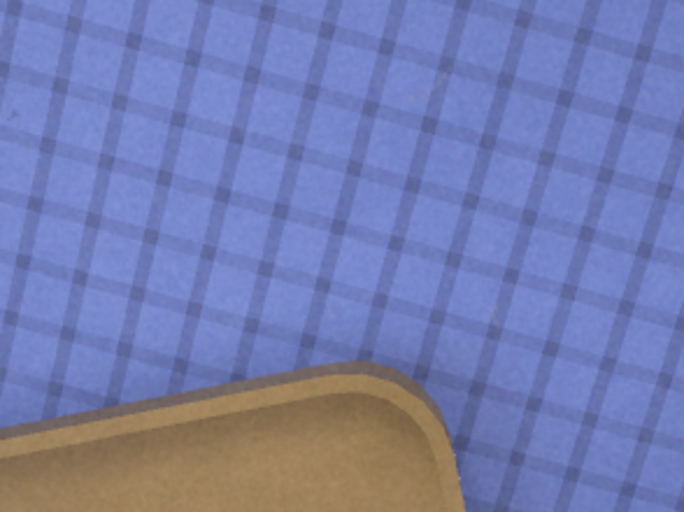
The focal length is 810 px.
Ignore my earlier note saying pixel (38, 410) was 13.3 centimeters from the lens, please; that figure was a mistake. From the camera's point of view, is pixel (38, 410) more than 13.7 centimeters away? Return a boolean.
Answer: true
